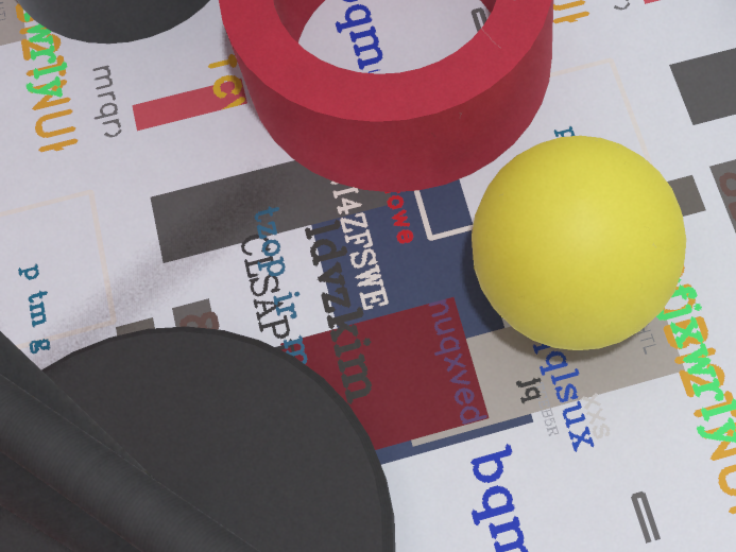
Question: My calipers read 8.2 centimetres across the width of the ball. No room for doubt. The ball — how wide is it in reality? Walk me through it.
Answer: Real size ≈ 8.2 cm, as given
So the width is 8.2 cm.
